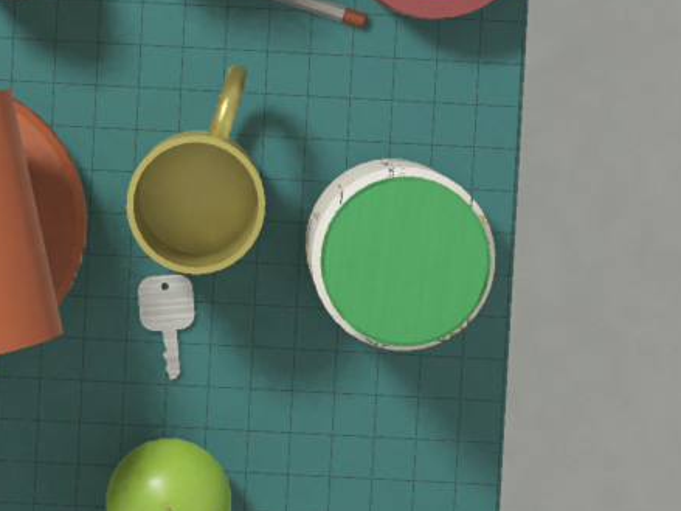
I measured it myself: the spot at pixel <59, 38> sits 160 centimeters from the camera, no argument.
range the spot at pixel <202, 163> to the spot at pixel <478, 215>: 18 centimeters
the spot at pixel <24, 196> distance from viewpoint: 146 centimeters
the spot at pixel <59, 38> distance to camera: 160 centimeters
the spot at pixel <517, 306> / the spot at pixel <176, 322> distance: 76 centimeters
